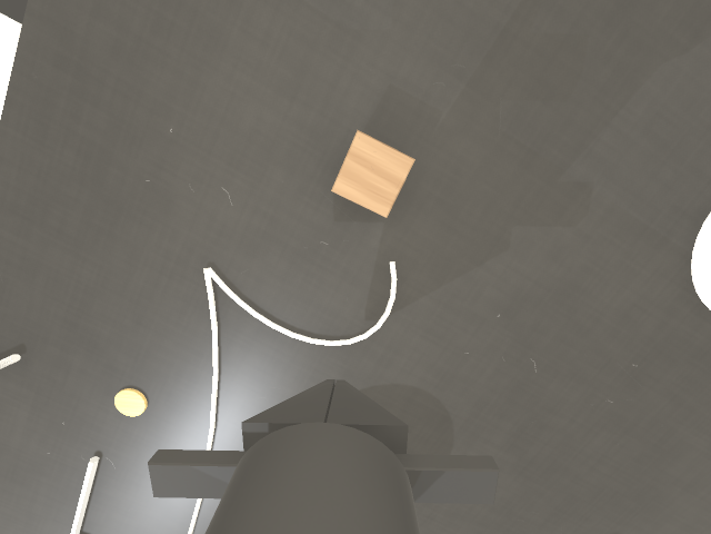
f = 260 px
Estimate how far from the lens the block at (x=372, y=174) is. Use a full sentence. The z-distance from the camera to the block at (x=372, y=174) is 123 mm.
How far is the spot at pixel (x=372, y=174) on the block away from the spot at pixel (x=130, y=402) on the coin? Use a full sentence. In the real scene, the spot at pixel (x=372, y=174) on the block and the spot at pixel (x=130, y=402) on the coin are separated by 210 mm, point to point.
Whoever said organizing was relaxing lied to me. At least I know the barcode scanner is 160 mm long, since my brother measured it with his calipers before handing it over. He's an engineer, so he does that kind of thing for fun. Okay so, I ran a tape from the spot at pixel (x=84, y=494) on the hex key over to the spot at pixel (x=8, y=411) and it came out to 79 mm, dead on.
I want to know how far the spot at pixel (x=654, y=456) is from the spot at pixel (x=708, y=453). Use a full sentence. The segment joining the spot at pixel (x=654, y=456) and the spot at pixel (x=708, y=453) has a length of 36 mm.
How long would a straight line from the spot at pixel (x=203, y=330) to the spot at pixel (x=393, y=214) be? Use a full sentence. As the crow flies, the spot at pixel (x=203, y=330) to the spot at pixel (x=393, y=214) is 138 mm.
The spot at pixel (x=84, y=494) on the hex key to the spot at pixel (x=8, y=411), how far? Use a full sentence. The segment joining the spot at pixel (x=84, y=494) on the hex key and the spot at pixel (x=8, y=411) has a length of 79 mm.
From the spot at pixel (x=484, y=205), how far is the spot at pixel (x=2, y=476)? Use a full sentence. Going straight from the spot at pixel (x=484, y=205) to the spot at pixel (x=2, y=476) covers 386 mm.
